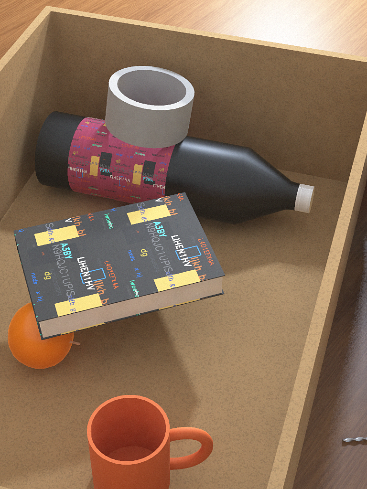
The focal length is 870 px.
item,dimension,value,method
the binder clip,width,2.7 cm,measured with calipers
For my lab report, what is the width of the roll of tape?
roughly 9.2 cm
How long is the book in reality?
roughly 17.7 cm
